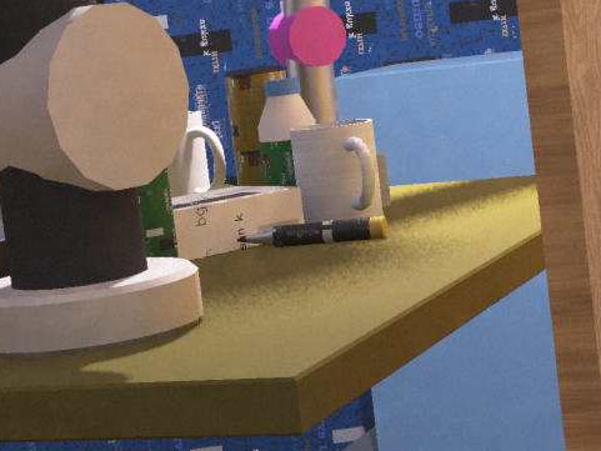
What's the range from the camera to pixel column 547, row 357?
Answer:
3.091 m
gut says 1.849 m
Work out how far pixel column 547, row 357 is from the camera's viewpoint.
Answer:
3.091 m
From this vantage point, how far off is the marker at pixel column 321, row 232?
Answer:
1.405 m
